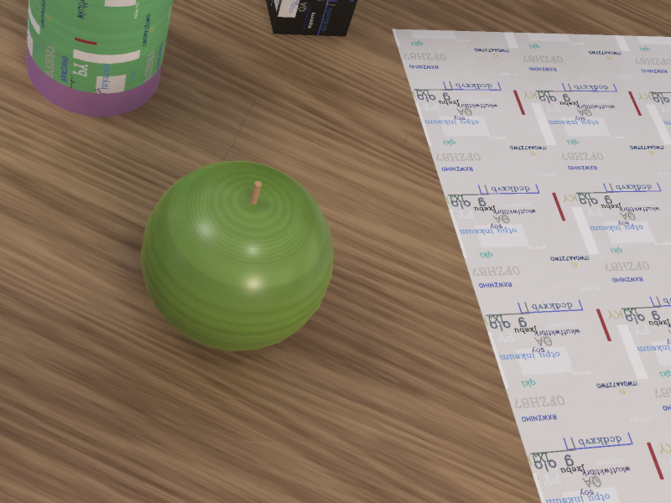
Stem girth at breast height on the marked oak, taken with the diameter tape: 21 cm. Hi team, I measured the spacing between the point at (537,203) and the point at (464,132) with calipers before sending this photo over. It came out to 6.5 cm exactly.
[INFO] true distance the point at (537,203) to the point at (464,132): 6.5 cm
